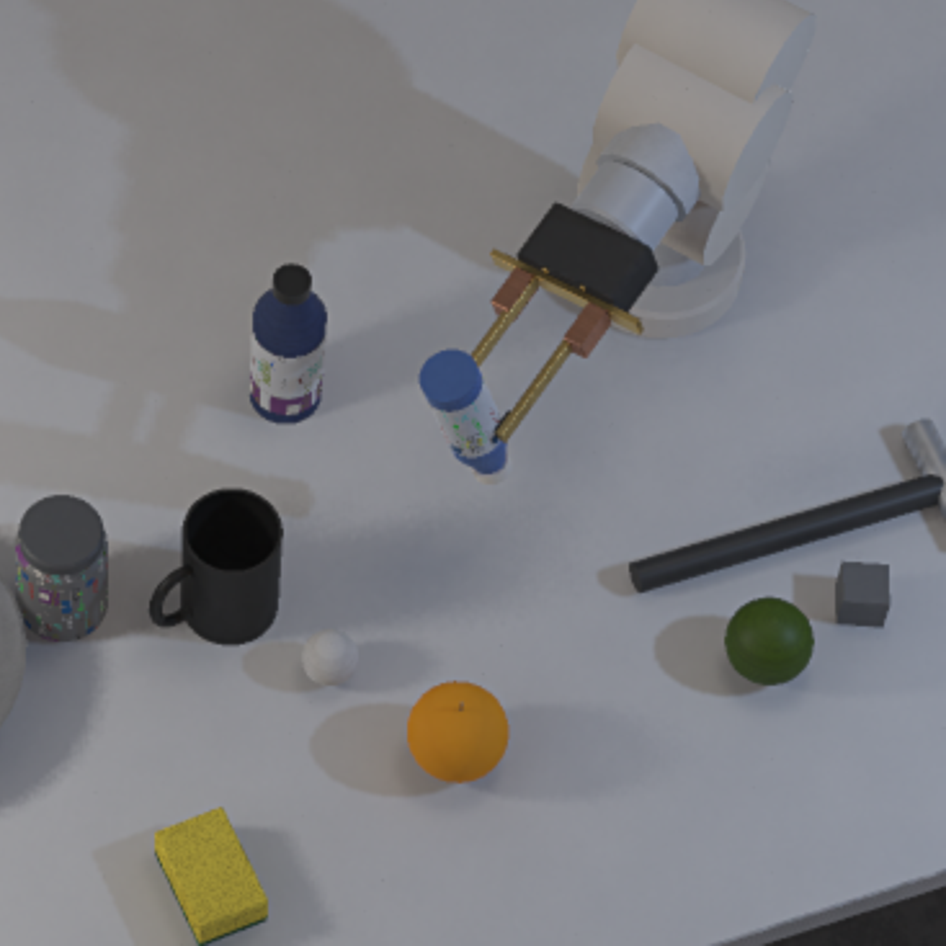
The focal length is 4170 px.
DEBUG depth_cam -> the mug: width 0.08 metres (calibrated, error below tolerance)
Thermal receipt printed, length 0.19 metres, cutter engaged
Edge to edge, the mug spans 0.08 metres.
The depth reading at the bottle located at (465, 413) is 3.06 metres.
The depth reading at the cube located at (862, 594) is 3.19 metres.
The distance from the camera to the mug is 3.24 metres.
